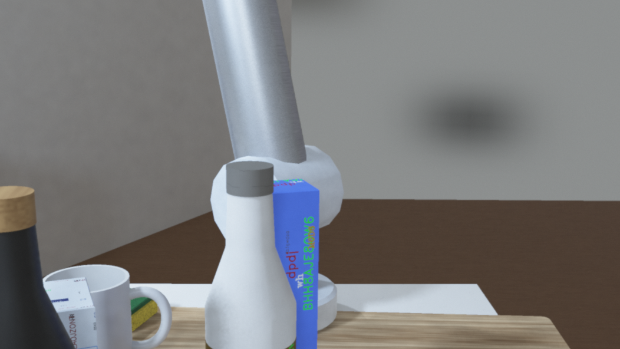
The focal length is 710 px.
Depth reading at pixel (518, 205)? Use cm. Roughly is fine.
511 centimetres

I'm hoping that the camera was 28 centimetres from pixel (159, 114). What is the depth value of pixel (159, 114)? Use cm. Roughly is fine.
427 centimetres

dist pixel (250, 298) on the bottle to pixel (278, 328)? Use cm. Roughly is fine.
3 centimetres

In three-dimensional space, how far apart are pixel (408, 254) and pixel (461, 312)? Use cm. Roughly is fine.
322 centimetres

